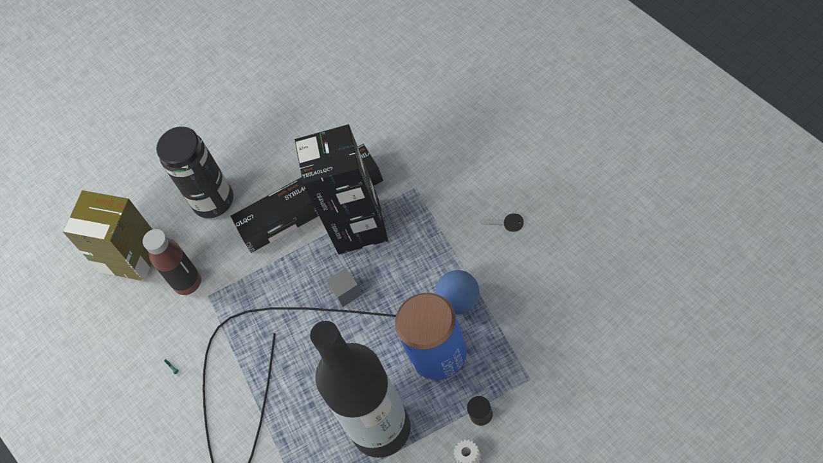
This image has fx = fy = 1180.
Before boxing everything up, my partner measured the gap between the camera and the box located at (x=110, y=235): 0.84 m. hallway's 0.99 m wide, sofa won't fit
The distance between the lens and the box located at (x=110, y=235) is 0.84 m.
